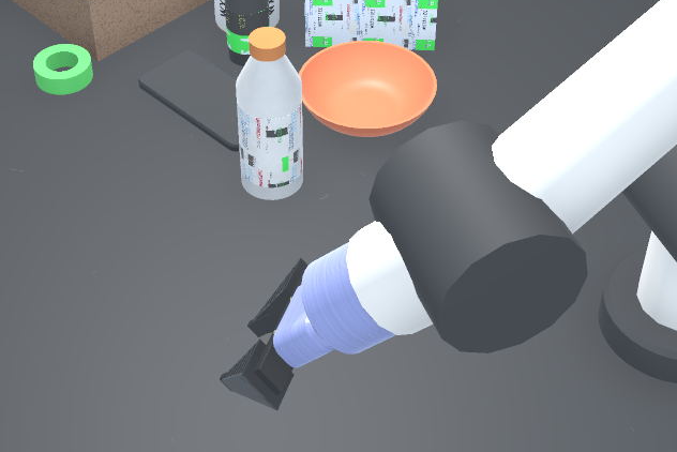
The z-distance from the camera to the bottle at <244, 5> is 1246 mm.
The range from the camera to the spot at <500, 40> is 1330 mm.
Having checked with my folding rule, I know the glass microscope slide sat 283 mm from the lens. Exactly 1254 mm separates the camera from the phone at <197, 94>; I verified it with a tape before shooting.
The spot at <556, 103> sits 768 mm from the camera.
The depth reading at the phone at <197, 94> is 1254 mm.
